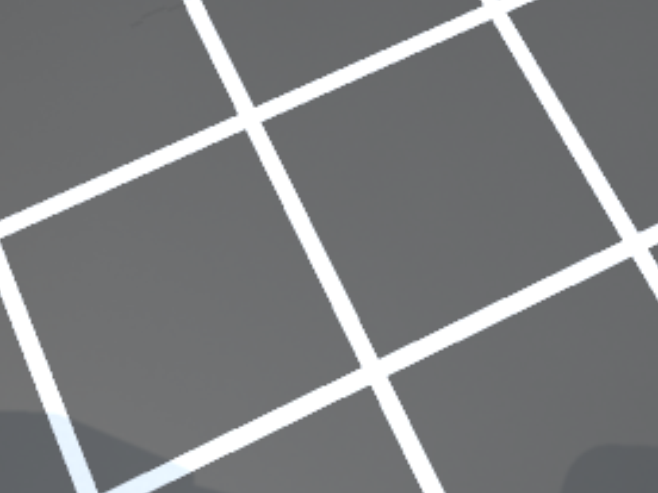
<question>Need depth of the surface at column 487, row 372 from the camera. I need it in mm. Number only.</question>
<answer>137</answer>
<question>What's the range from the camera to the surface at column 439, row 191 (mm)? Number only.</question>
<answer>142</answer>
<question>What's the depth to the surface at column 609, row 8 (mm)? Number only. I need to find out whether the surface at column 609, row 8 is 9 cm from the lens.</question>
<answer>149</answer>
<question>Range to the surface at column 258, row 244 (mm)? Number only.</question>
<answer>141</answer>
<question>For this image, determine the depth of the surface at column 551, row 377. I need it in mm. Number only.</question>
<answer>136</answer>
